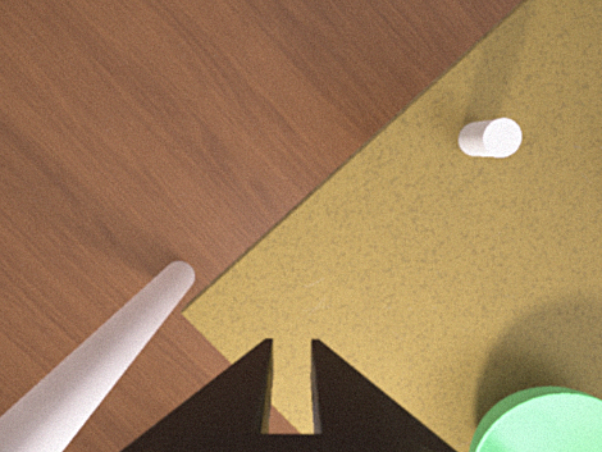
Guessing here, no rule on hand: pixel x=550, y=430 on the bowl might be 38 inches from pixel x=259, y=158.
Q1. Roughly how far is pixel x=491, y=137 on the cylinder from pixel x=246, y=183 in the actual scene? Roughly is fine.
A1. 38 inches

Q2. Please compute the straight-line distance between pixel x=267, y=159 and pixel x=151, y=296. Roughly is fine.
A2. 20 inches

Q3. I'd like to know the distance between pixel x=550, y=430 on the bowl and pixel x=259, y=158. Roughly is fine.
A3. 39 inches

